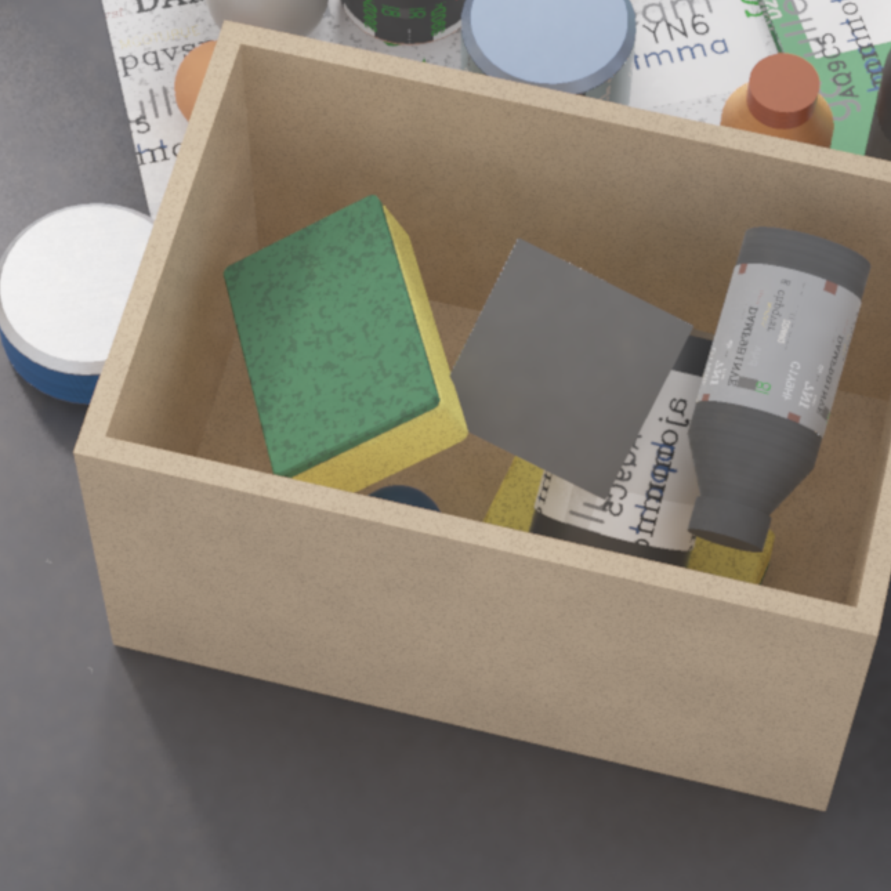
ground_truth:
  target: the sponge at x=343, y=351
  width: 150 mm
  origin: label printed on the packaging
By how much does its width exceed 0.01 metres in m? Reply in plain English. That would be 0.14 metres.
